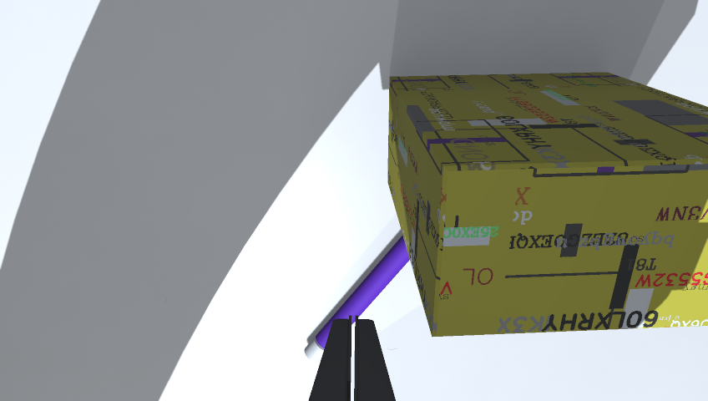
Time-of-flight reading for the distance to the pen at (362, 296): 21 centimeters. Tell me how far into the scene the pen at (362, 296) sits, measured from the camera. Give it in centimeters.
21 centimeters
